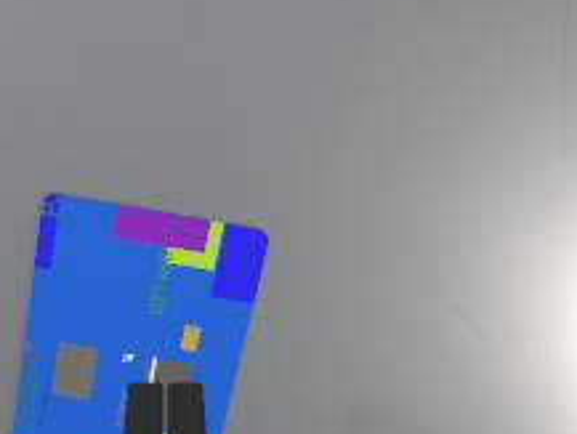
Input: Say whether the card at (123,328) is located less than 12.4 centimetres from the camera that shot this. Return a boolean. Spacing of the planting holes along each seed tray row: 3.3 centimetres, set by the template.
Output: false
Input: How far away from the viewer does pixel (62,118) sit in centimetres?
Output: roughly 16.1 centimetres
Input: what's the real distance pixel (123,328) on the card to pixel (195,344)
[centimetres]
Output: roughly 1.8 centimetres
